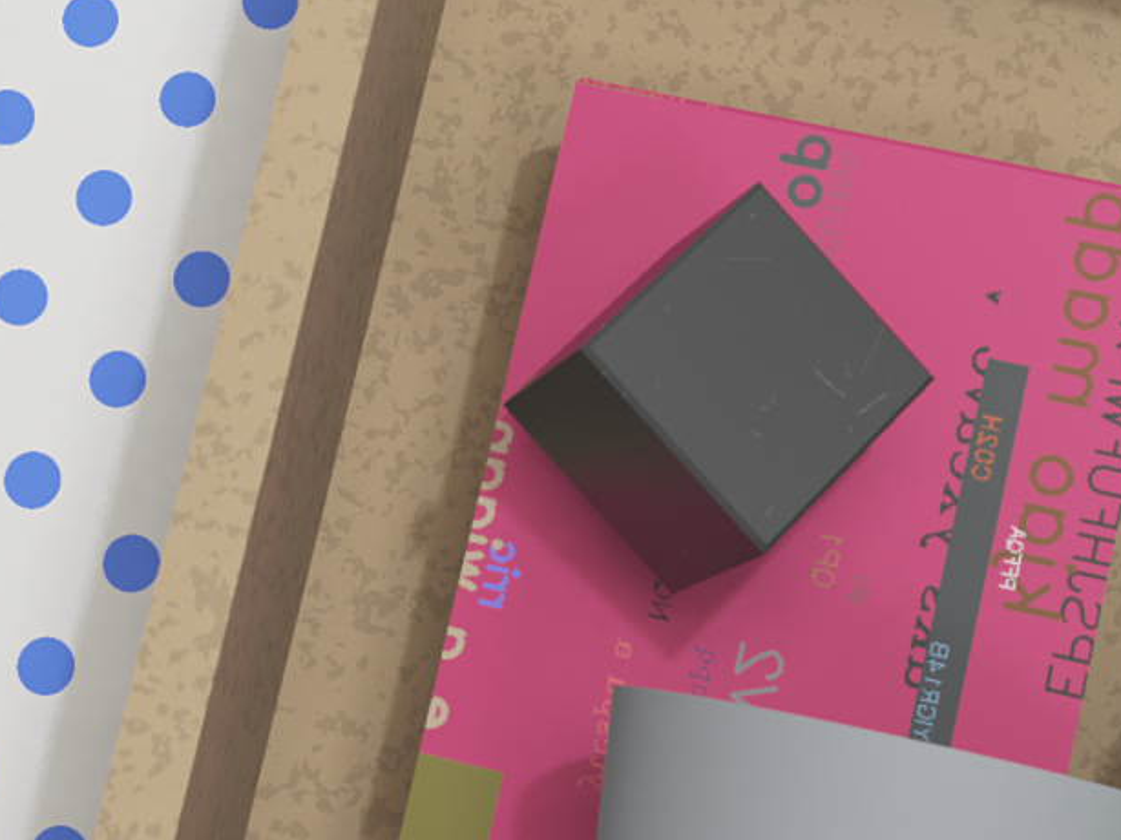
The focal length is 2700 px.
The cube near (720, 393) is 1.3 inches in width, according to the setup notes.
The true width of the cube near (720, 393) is 1.3 inches.
